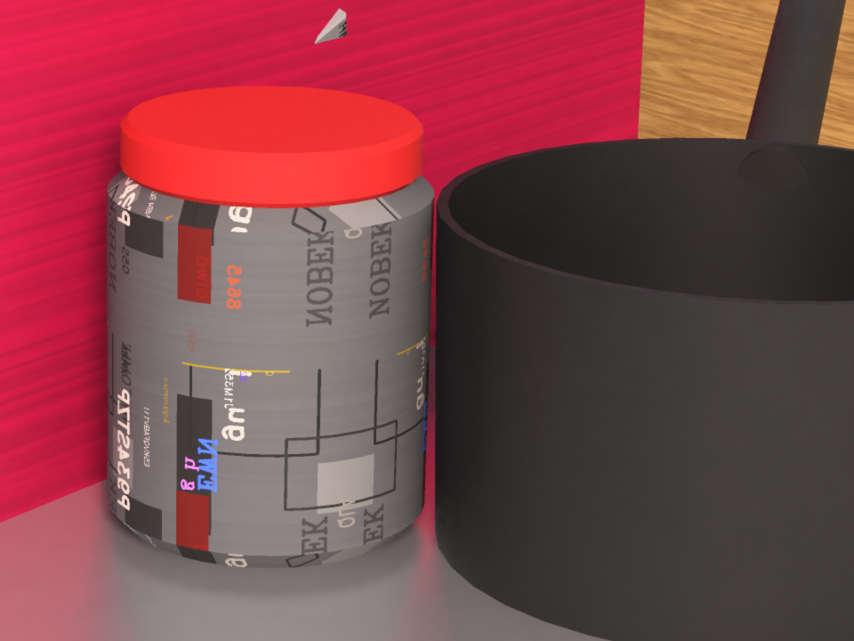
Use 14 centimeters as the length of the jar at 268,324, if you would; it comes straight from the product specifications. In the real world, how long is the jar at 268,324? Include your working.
Physical size ≈ 14.0 cm, as given
There's nothing to calculate: the length is 14.0 cm.
